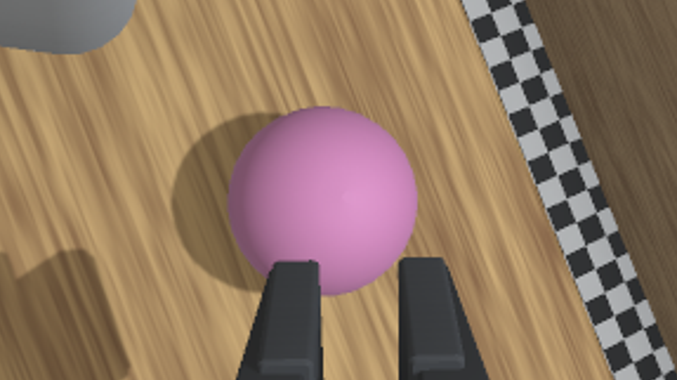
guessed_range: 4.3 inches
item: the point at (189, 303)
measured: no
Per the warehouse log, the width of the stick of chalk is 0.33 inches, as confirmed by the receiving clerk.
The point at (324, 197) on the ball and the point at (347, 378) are 2.3 inches apart.
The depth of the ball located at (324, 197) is 7.3 inches.
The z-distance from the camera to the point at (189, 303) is 8.6 inches.
